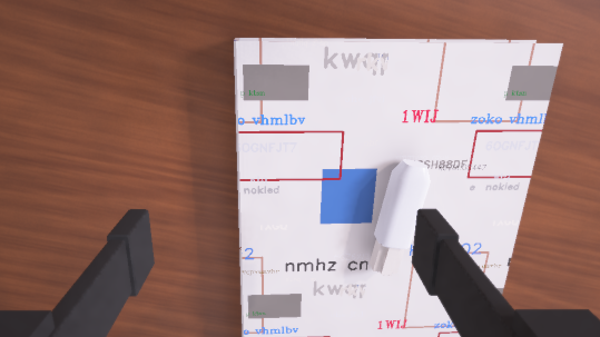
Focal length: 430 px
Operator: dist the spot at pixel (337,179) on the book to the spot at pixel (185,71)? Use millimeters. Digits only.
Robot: 82
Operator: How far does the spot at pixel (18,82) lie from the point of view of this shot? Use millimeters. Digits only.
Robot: 181
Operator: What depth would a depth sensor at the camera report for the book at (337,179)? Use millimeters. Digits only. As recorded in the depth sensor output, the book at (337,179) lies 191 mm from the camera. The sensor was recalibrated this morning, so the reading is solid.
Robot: 191
